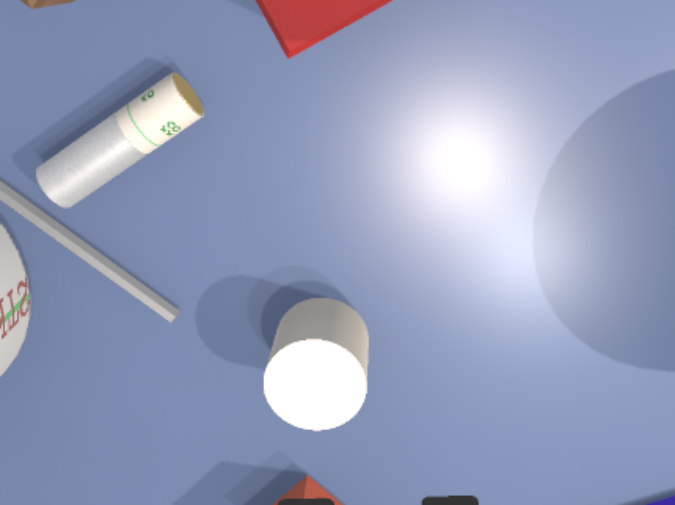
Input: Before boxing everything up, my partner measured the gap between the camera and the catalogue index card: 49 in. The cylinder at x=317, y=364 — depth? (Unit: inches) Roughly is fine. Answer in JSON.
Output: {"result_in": 9}
